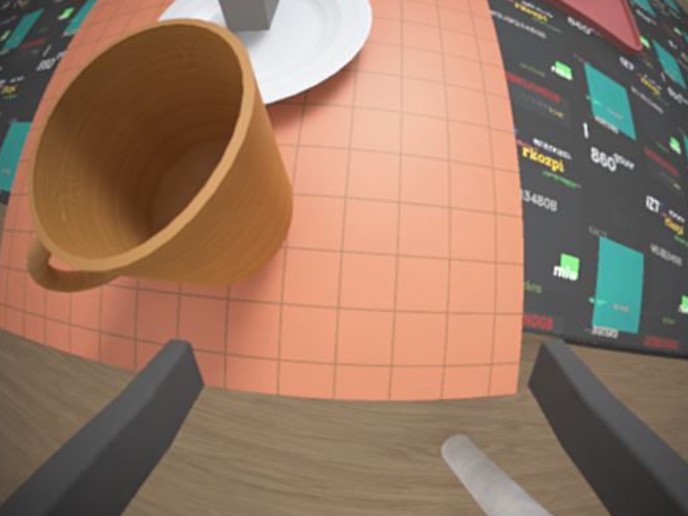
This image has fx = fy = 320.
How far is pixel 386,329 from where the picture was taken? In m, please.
0.159

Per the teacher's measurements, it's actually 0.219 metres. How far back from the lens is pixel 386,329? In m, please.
0.219

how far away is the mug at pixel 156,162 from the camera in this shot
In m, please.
0.202

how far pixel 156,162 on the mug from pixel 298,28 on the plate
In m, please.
0.174

